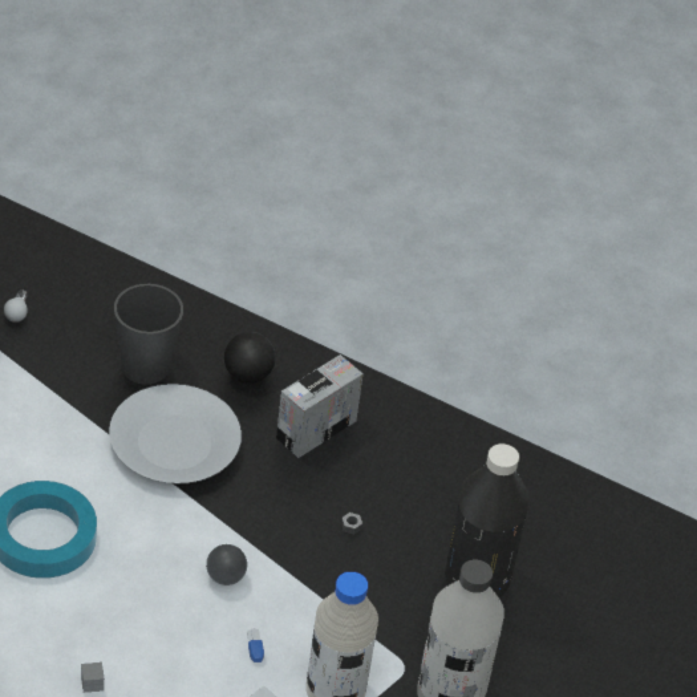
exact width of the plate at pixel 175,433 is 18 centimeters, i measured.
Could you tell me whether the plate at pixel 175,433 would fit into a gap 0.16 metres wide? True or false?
False.
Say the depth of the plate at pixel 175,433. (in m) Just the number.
3.62
